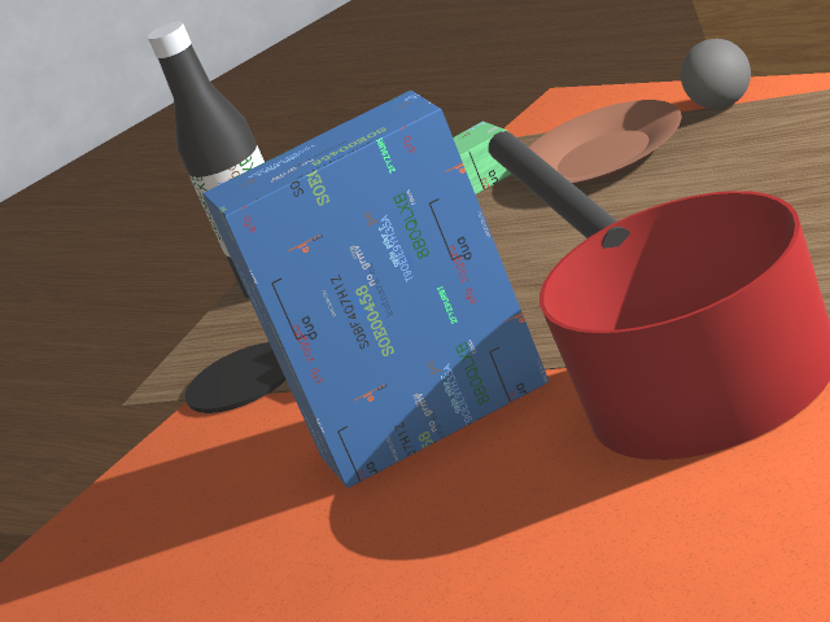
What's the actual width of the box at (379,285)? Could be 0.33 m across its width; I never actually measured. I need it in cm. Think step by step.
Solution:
Depth: about 149.1 cm
Opposite edges: (269, 339), (492, 238)
Size in the image = sqrt((492 - 269)^2 + (339 - 238)^2) = 245 px
Focal length: about 2270 px
Physical size = depth * size in the image / focal length = 149.1 * 245 / 2270 = 16.1 cm
